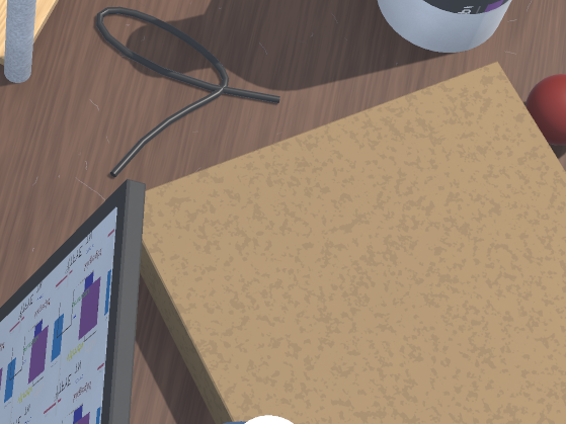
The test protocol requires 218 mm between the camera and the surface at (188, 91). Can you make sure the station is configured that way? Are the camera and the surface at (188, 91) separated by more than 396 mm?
Yes.
